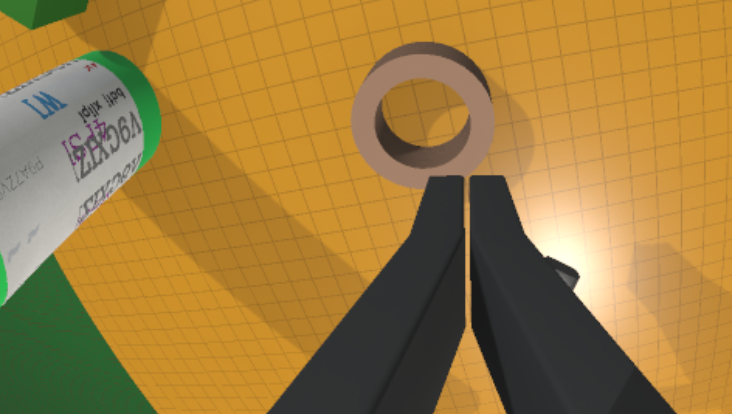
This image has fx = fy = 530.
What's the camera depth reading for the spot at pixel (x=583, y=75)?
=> 17.4 cm
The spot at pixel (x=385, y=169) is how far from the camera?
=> 18.4 cm
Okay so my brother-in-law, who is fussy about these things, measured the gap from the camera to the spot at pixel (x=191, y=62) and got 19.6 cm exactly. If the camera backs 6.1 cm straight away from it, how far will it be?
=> 25.7 cm
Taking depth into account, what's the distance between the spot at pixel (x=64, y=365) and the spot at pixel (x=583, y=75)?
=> 192.3 cm
